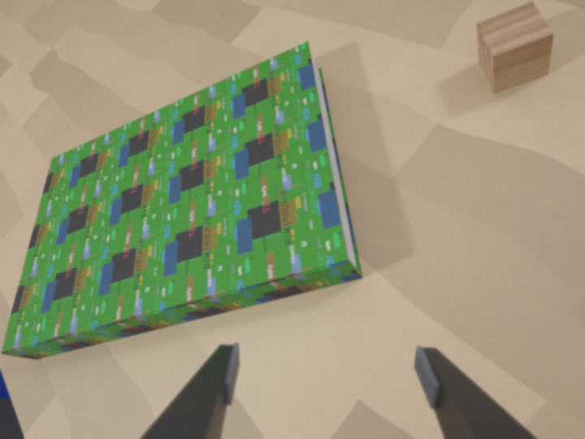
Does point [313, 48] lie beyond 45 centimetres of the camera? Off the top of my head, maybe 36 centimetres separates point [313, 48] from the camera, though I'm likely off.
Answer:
Nope
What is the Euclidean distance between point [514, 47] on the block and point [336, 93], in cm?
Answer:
Around 11.3 centimetres
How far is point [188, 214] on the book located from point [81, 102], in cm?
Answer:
Around 27 centimetres
